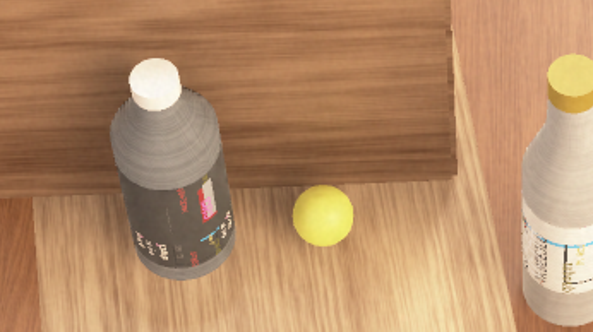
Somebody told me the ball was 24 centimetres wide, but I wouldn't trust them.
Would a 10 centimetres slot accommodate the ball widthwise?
yes
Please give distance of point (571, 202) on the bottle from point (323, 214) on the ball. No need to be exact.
about 20 centimetres
